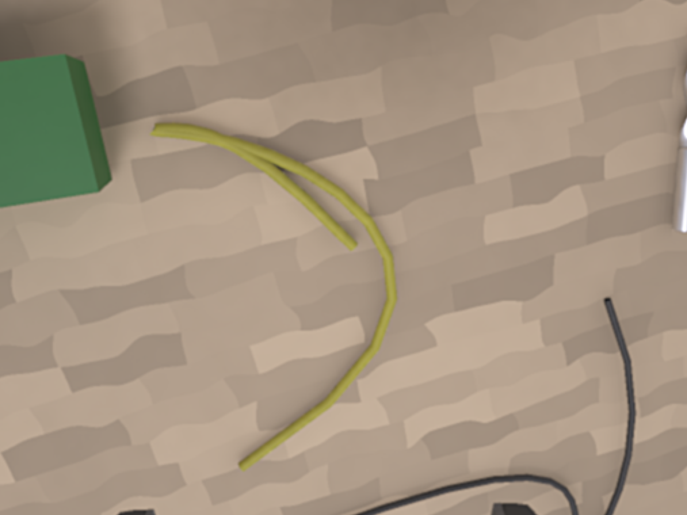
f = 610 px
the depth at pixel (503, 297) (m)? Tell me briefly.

In camera coordinates, pixel (503, 297) has a depth of 0.302 m.

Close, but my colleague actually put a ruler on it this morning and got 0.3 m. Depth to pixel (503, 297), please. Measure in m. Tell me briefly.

The distance from the camera to pixel (503, 297) is 0.3 m.

